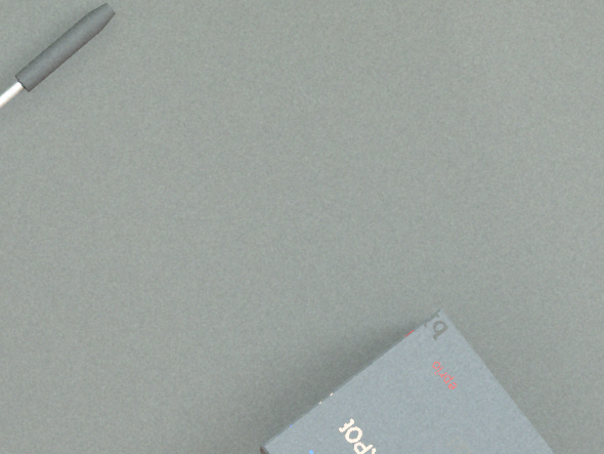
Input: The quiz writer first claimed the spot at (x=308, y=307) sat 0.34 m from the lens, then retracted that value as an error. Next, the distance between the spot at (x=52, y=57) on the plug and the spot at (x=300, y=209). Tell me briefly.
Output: Just about 0.098 m.
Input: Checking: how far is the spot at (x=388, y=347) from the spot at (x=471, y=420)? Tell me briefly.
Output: roughly 0.046 m
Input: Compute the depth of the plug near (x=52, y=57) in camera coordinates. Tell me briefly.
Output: 0.804 m from the camera.
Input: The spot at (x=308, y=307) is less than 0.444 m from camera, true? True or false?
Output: false
